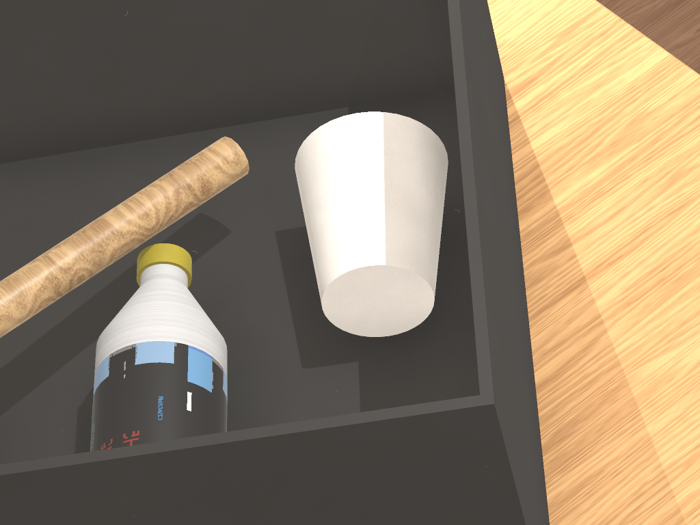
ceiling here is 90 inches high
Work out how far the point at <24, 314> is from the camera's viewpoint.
Roughly 47 inches from the viewpoint.
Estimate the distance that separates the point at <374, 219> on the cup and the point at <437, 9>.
6.5 inches
